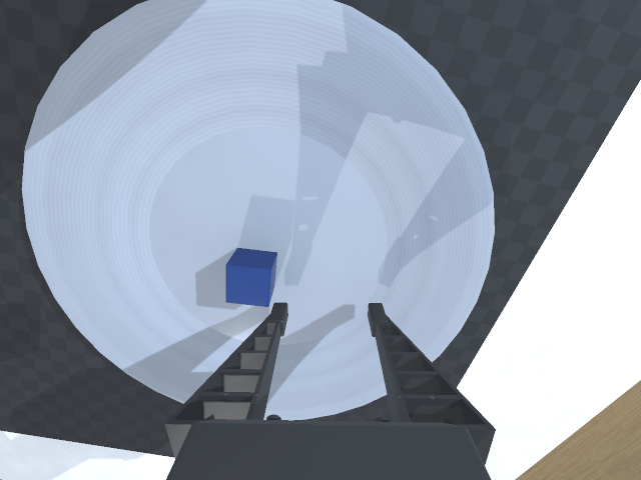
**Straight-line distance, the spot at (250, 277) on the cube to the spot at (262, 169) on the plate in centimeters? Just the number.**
6

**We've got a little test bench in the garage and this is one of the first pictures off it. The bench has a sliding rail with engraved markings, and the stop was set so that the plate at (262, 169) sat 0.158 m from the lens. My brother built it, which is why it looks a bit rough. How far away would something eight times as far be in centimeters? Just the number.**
126.4

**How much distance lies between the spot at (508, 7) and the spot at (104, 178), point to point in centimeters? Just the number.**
21.9

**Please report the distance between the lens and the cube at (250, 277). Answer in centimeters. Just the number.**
15.6

